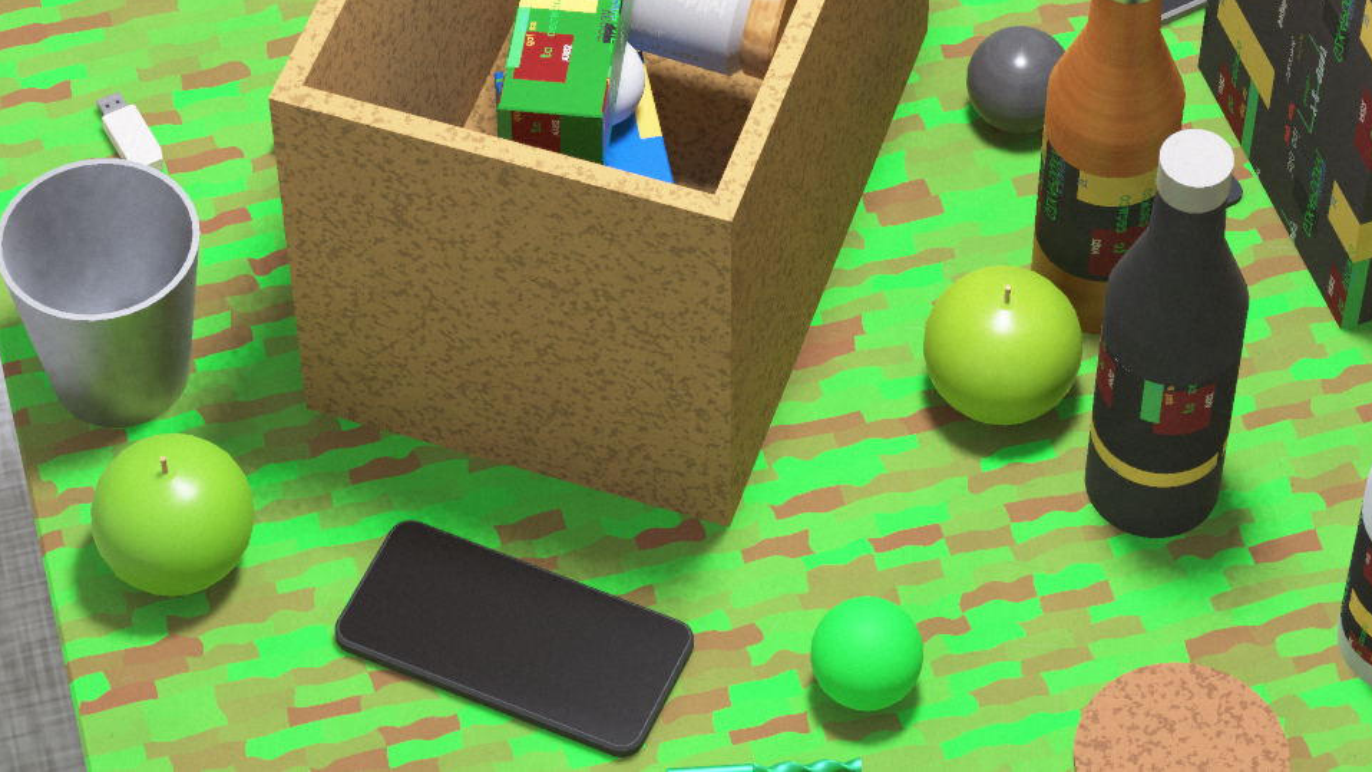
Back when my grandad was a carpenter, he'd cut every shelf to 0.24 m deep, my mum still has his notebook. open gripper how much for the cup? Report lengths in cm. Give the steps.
Depth: about 190.5 cm
Edges: (26, 329), (198, 250)
Apparent span = sqrt((198 - 26)^2 + (329 - 250)^2) = 189 px
Focal length: about 4410 px
True span = depth * apparent span / focal length = 190.5 * 189 / 4410 = 8.2 cm
